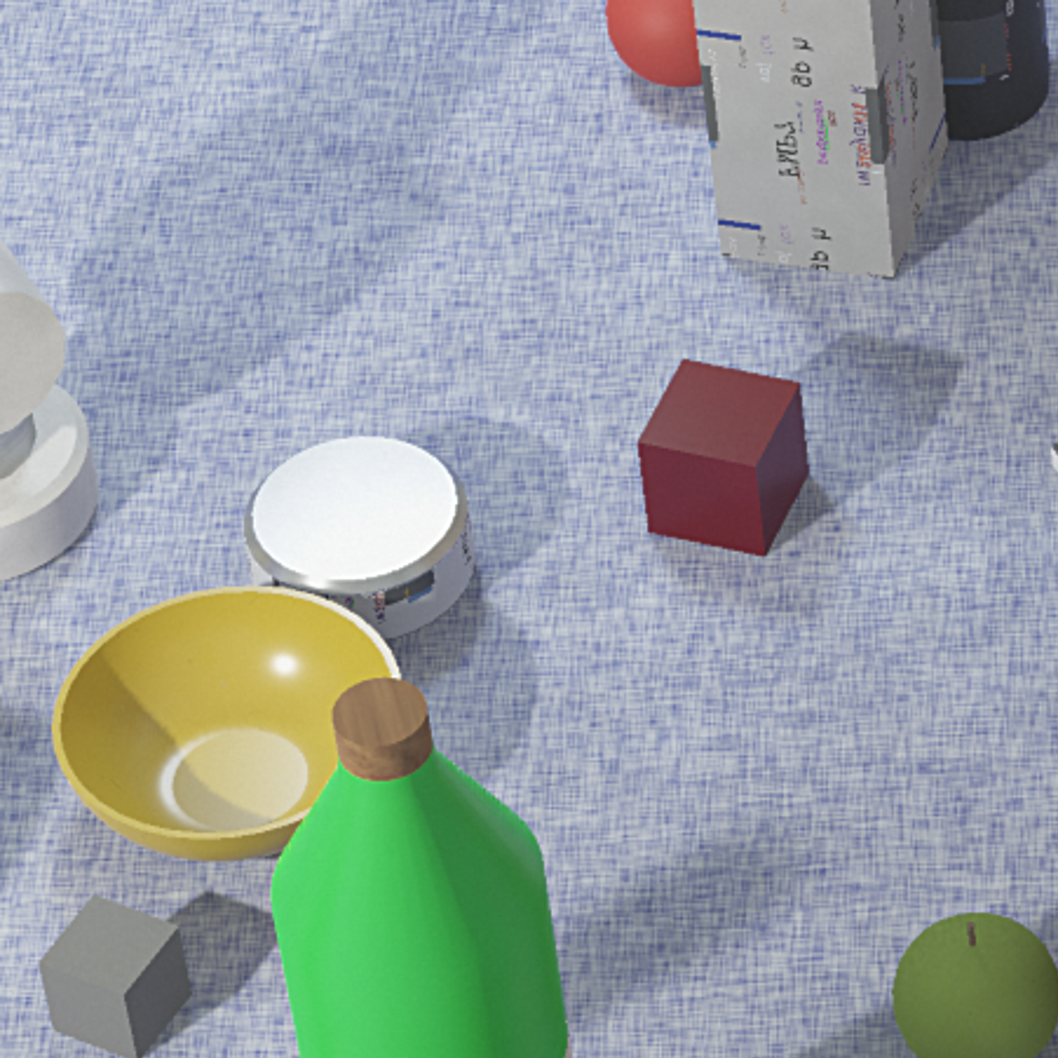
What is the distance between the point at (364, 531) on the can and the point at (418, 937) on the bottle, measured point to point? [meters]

0.46 metres.

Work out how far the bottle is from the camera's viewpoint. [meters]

2.26 metres.

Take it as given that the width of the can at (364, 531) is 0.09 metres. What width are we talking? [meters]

0.09 metres.

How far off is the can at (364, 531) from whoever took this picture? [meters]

2.77 metres.

